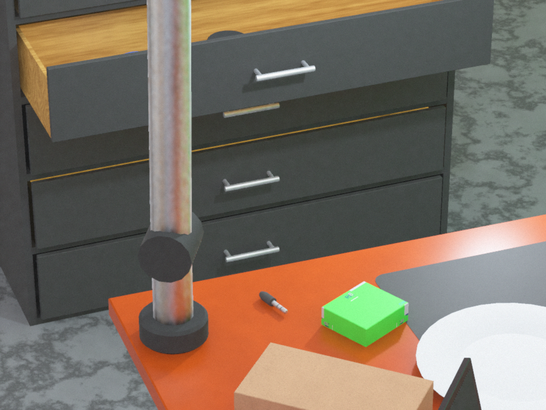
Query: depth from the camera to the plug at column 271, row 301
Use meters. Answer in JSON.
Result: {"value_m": 2.7}
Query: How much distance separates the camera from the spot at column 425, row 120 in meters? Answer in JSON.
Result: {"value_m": 4.07}
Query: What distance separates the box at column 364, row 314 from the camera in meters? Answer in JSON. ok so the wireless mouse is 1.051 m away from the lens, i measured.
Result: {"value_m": 2.63}
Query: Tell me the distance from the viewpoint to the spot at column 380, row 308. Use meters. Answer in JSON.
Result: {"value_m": 2.64}
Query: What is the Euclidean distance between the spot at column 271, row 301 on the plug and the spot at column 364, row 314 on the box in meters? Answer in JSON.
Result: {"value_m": 0.14}
